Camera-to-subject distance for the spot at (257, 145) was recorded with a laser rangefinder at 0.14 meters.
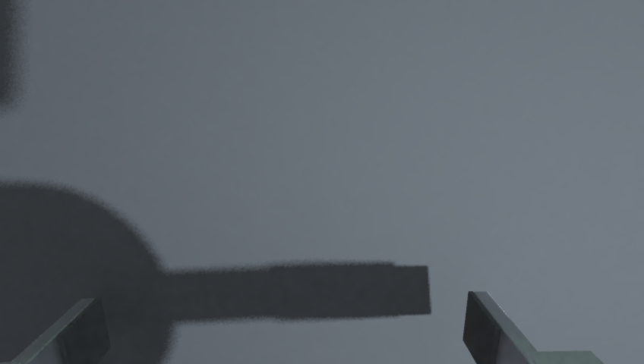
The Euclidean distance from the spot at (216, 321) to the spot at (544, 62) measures 0.177 meters.
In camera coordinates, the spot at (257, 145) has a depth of 0.14 meters.
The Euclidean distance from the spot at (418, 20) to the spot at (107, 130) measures 0.131 meters.
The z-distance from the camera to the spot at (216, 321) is 0.15 meters.
